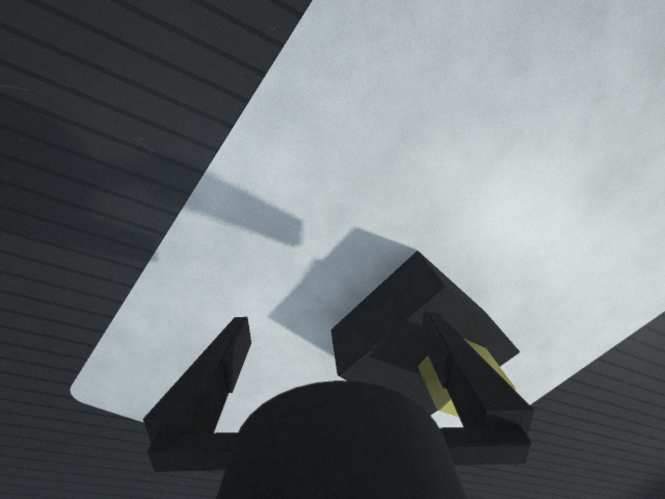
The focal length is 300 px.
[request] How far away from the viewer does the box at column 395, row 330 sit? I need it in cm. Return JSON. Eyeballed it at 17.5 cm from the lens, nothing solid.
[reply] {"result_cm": 16.1}
